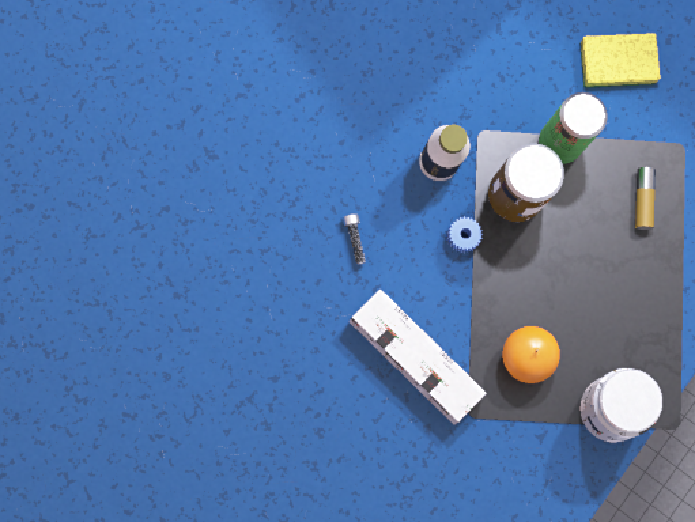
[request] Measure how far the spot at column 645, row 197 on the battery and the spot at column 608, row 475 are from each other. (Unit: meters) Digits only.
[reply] 0.32
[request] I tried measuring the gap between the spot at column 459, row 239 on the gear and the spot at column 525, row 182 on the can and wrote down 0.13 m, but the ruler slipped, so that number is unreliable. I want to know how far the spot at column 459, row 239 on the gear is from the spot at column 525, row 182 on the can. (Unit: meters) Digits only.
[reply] 0.12
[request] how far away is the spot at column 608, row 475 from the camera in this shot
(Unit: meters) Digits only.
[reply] 2.34
